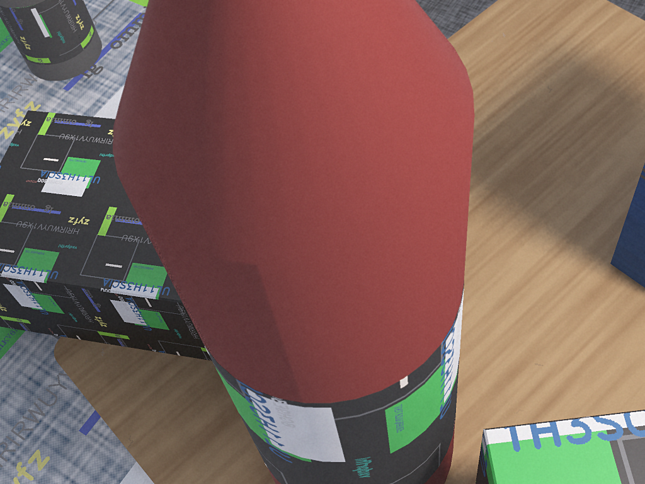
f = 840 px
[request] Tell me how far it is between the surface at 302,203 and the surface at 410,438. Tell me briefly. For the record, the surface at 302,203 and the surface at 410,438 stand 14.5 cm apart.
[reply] Straight line: 14.5 cm.
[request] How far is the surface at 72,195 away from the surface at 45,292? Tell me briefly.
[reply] I get 5.1 cm.
